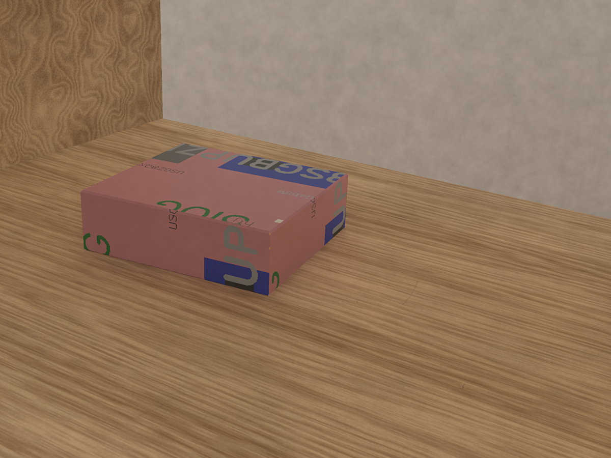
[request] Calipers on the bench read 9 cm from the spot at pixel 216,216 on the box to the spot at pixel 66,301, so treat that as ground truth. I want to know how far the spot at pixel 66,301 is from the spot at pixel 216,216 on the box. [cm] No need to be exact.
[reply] 9 cm
